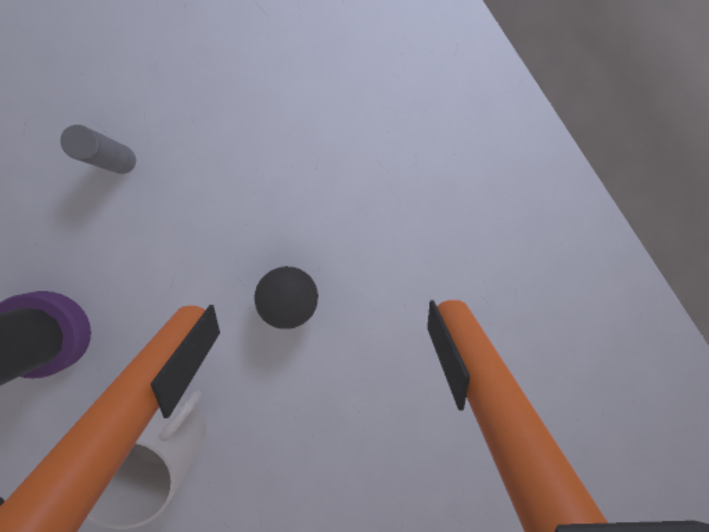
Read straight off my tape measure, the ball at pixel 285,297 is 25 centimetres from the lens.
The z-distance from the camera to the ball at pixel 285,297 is 25 centimetres.
